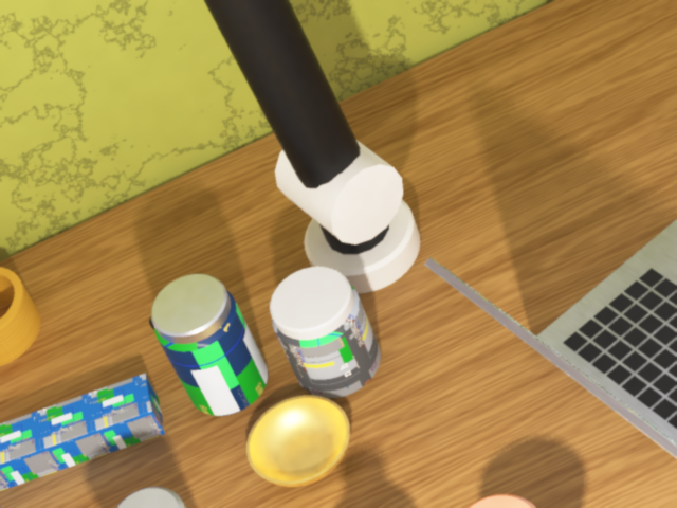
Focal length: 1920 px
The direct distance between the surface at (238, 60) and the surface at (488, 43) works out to 0.45 m.
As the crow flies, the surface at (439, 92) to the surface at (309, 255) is 0.26 m.
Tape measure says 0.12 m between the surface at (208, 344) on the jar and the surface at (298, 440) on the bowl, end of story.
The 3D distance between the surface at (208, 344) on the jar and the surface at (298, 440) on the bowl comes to 0.12 m.
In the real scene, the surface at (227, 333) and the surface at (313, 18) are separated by 0.39 m, point to point.
